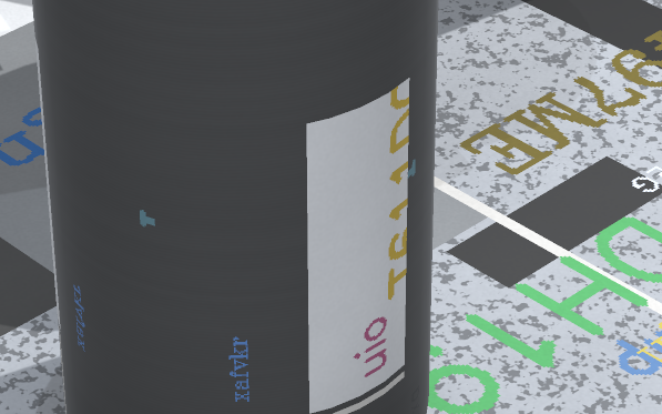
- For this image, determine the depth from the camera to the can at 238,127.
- Around 39.9 centimetres.
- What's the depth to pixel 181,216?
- Around 41 centimetres.
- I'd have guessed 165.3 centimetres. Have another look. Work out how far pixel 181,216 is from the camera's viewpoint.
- Around 41 centimetres.
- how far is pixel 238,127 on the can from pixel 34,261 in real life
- Around 12.6 centimetres.
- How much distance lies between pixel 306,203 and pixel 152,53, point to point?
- Around 3.6 centimetres.
